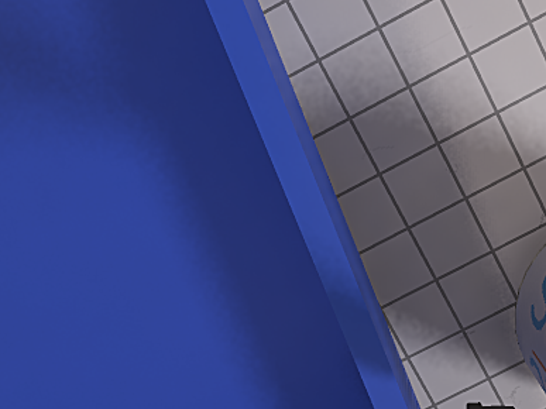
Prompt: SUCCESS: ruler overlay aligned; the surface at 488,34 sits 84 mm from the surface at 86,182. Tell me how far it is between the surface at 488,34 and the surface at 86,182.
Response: 84 mm

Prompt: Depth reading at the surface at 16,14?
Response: about 157 mm

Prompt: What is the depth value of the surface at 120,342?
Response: about 177 mm

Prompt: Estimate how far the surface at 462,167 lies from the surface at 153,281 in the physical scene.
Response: about 67 mm

